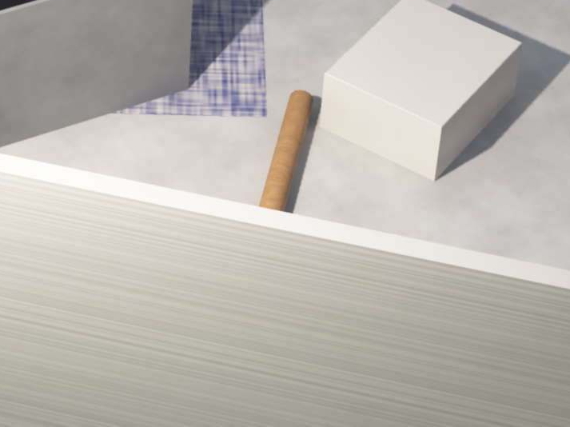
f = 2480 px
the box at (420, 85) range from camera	2.46 meters
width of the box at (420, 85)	0.16 meters
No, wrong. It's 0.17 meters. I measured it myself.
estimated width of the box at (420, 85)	0.17 meters
